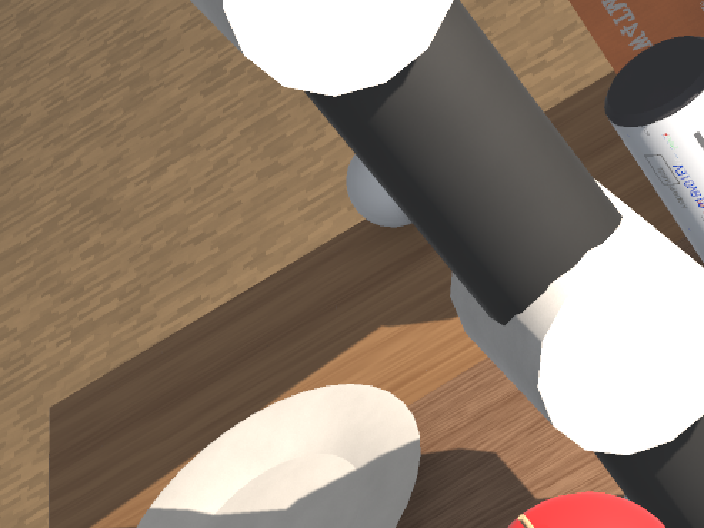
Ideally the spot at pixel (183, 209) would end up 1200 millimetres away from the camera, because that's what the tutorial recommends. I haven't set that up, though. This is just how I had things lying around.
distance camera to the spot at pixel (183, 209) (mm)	3222
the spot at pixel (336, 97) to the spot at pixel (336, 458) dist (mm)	448
